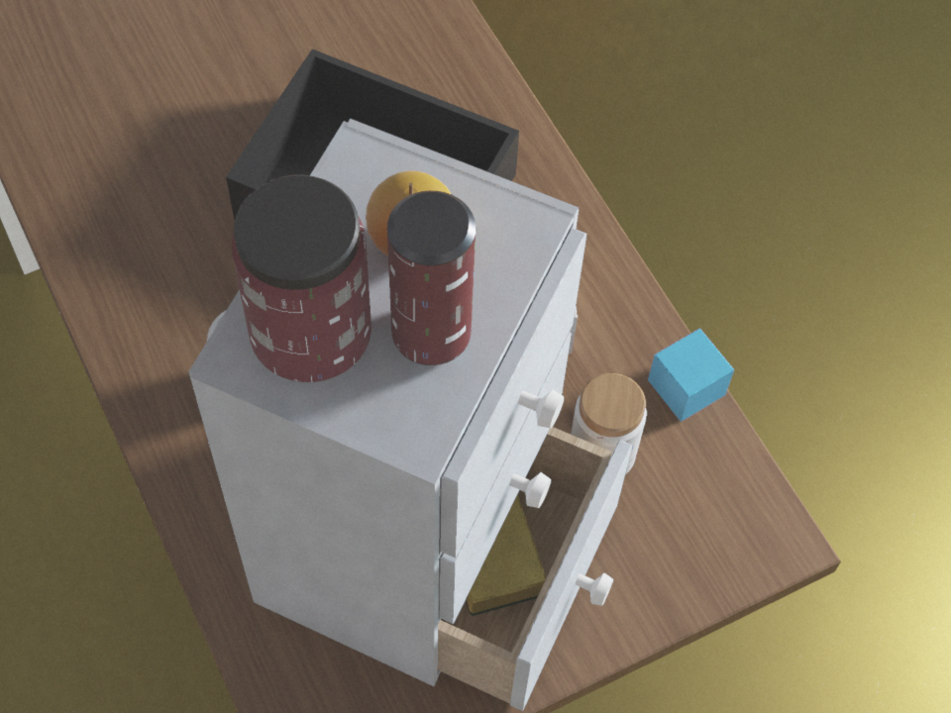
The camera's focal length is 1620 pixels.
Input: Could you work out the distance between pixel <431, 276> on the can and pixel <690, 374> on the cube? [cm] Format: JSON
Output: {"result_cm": 58.4}
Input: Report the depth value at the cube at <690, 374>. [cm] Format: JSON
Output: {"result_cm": 149.1}
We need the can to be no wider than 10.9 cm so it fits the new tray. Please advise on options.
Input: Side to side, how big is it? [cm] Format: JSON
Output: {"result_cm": 5.1}
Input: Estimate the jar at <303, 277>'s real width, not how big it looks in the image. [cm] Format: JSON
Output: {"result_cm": 7.9}
